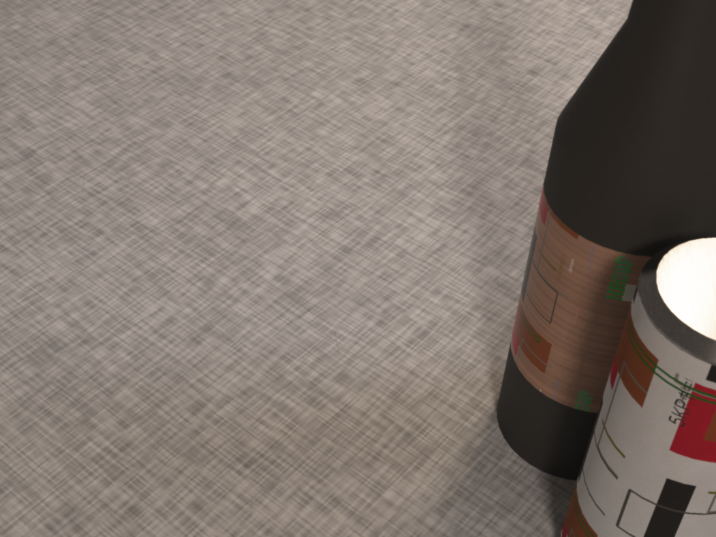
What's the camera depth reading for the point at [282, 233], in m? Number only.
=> 0.52
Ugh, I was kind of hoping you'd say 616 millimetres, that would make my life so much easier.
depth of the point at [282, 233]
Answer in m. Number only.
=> 0.52
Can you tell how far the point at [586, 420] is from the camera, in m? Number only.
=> 0.397
